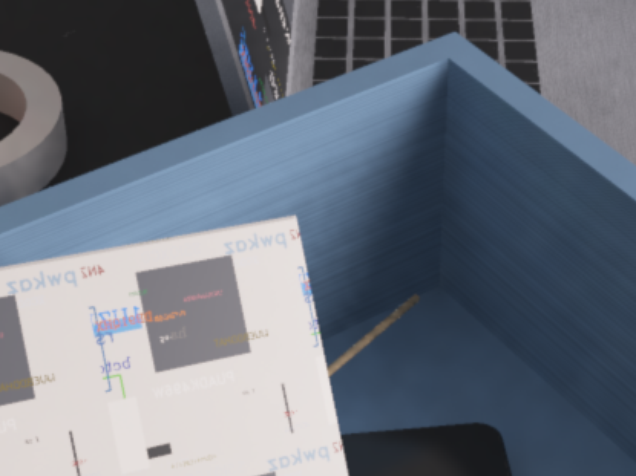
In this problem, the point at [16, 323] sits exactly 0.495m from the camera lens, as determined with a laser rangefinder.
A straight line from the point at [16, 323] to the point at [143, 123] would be 0.588m long.
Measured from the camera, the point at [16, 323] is 0.495m away.
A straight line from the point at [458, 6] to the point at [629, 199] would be 0.407m long.
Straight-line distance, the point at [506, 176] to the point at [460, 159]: 0.038m.
